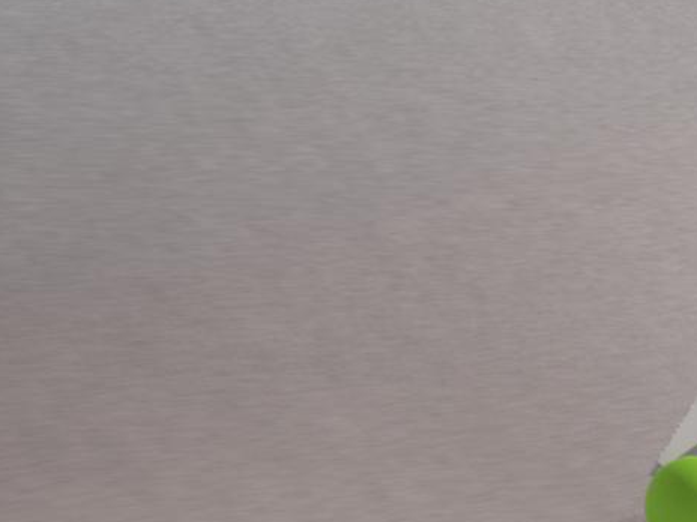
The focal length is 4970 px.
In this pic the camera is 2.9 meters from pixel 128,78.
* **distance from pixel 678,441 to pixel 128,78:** 0.4 meters
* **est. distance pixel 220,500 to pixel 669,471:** 0.3 meters
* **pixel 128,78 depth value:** 2.9 meters
